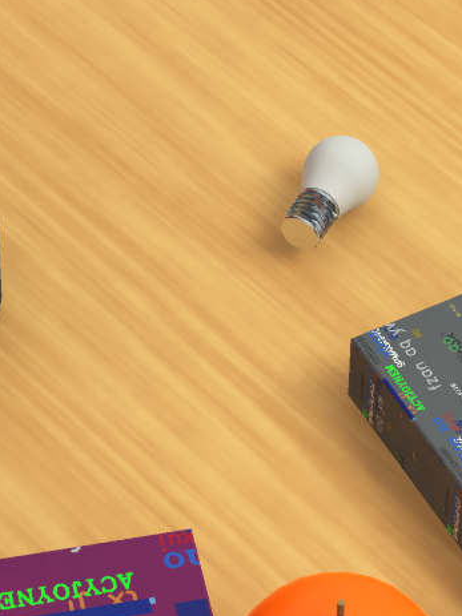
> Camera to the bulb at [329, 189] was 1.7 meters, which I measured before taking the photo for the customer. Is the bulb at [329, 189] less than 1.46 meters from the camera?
no
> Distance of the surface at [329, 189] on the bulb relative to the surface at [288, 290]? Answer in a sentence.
The Euclidean distance from the surface at [329, 189] on the bulb to the surface at [288, 290] measures 0.05 meters.
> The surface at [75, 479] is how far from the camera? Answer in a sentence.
In camera coordinates, the surface at [75, 479] has a depth of 1.62 meters.
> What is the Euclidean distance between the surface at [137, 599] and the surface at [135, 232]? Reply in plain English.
Straight-line distance, the surface at [137, 599] to the surface at [135, 232]: 0.26 meters.
